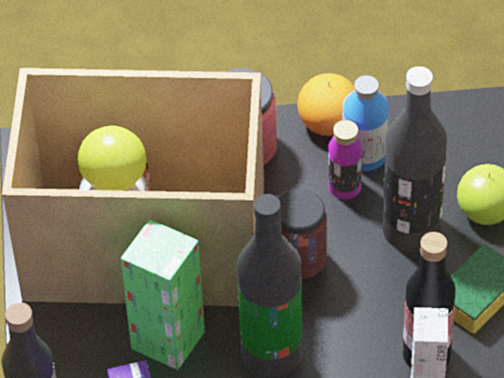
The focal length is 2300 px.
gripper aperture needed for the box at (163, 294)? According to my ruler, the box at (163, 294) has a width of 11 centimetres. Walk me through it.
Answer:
Real span = 11.0 cm (your figure)
There's nothing to calculate: the width is 11.0 cm.
